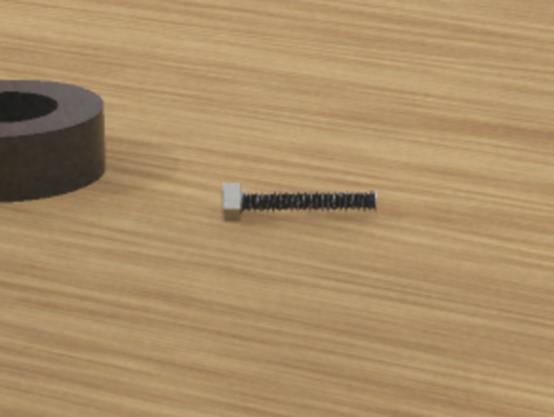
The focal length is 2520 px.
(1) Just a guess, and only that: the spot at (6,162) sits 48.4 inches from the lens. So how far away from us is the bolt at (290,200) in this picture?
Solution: ~26.5 inches
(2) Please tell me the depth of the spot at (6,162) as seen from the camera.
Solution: ~27.2 inches
